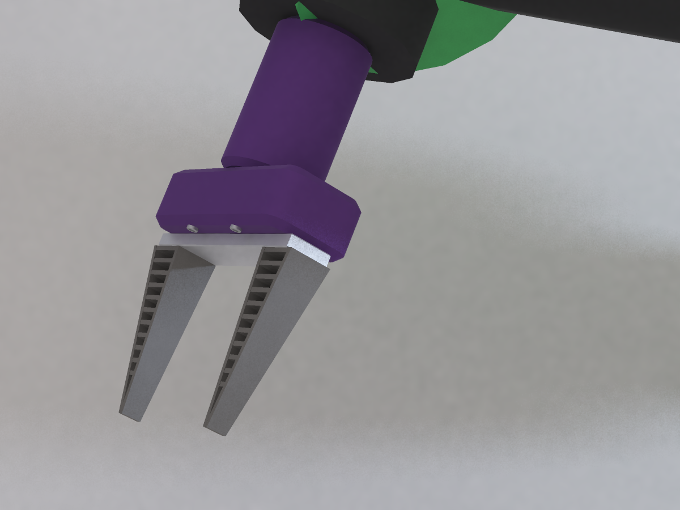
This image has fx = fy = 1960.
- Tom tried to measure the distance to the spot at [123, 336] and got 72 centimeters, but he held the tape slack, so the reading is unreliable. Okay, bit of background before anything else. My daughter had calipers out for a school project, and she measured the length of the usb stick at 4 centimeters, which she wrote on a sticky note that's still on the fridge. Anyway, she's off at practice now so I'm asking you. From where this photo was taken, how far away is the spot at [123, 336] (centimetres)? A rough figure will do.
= 97
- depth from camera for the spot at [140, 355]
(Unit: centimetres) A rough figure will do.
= 81
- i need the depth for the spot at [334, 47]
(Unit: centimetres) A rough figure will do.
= 80
